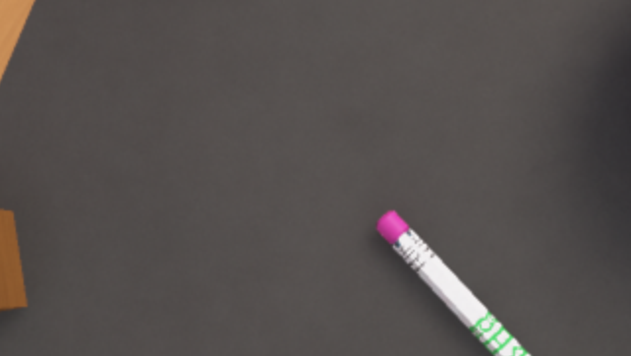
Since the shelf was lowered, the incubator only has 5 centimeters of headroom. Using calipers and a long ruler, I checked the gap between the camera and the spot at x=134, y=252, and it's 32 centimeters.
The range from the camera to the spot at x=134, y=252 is 32 centimeters.
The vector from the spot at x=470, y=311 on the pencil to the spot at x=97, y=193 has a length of 13 centimeters.
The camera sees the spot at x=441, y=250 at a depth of 30 centimeters.
